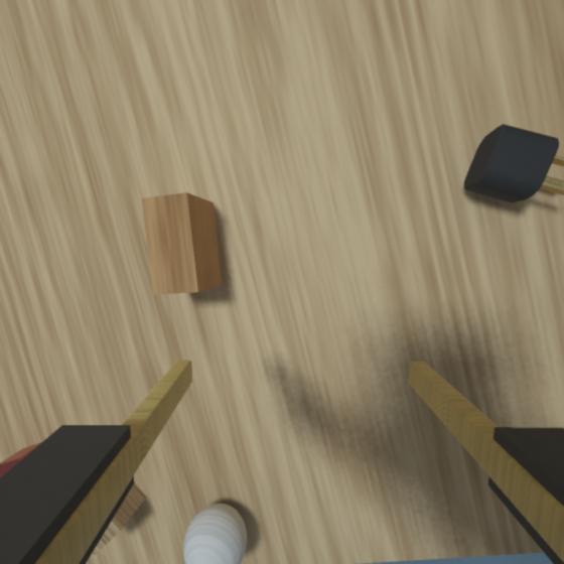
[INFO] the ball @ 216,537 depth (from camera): 18.8 centimetres
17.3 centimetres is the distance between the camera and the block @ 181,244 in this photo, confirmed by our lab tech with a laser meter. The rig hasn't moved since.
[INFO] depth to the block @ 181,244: 17.3 centimetres
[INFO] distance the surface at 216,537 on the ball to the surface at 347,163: 24.5 centimetres
